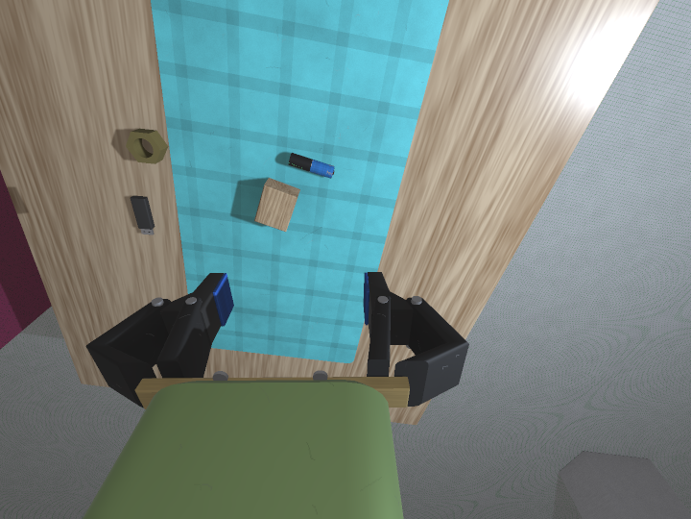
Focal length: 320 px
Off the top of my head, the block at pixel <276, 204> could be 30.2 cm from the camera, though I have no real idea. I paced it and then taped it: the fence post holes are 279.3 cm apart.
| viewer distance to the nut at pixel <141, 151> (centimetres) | 35.4 |
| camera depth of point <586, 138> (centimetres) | 101.4 |
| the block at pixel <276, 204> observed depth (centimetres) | 36.5 |
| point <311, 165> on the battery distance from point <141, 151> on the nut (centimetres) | 18.8 |
